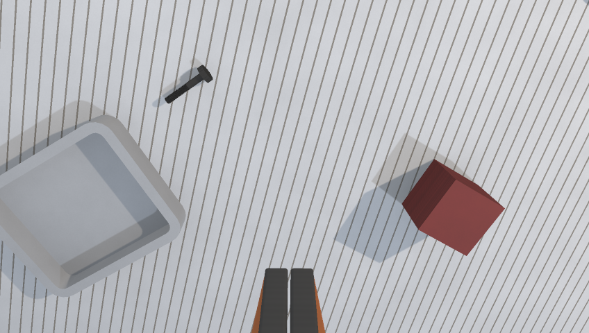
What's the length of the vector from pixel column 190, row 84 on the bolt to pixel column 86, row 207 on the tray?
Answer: approx 5 inches
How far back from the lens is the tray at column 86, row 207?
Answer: 13.1 inches.
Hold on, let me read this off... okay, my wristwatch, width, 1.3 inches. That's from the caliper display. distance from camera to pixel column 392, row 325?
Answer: Roughly 15.2 inches from the viewpoint.
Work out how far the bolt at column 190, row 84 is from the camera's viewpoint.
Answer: I'd estimate 11.8 inches.
